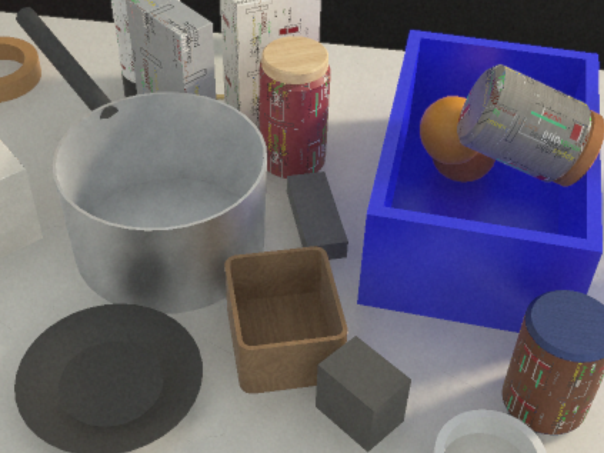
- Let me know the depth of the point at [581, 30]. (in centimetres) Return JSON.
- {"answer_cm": 147.6}
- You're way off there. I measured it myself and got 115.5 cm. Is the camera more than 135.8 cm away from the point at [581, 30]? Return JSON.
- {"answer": false}
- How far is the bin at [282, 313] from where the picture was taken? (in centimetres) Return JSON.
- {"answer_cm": 68}
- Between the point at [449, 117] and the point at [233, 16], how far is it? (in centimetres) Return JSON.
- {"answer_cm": 19.5}
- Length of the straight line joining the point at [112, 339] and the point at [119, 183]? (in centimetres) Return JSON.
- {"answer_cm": 16.1}
